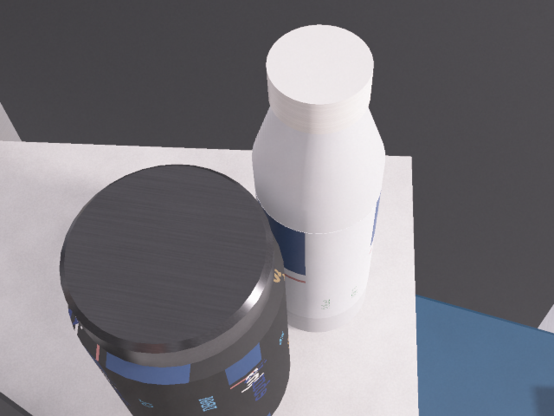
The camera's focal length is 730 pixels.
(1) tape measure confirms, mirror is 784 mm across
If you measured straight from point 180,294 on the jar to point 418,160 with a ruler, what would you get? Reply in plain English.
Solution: Roughly 567 mm.
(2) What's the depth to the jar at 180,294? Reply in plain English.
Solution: It's about 208 mm away.
